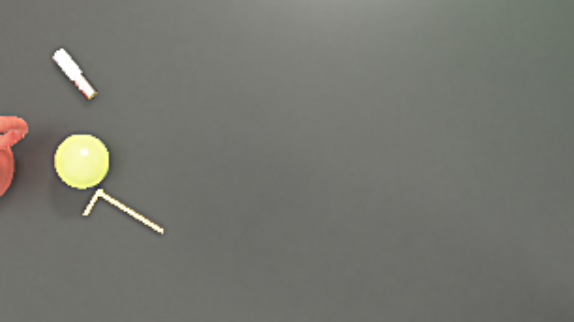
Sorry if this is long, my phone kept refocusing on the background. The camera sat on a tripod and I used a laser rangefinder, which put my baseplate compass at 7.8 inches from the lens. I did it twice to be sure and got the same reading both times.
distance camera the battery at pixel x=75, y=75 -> I'd say 15.8 inches.
